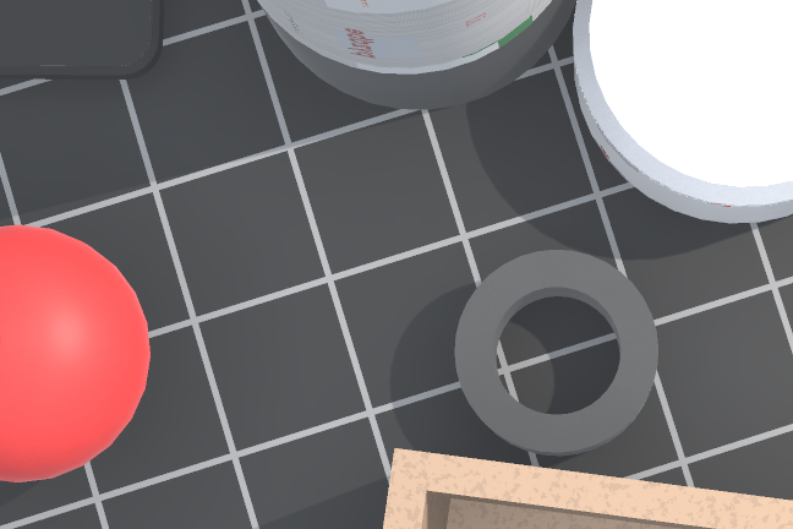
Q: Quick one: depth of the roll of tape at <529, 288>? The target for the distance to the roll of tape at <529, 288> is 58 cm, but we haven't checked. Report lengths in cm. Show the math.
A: Physical size ≈ 5.1 cm
Edges: (485, 279), (629, 424)
Size in pixels = √((629 − 485)² + (424 − 279)²) = 204 px
Focal length ≈ 1980 px
Distance from the camera = focal length × physical size / size in pixels = 1980 × 5.1 / 204 = 49.5 cm
